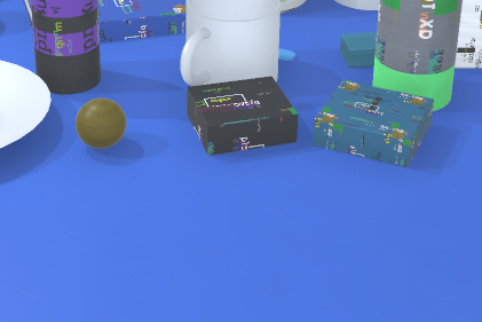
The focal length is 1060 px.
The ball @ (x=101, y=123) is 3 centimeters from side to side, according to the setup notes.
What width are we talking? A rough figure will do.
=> 3 centimeters
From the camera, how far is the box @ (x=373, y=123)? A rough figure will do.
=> roughly 66 centimeters
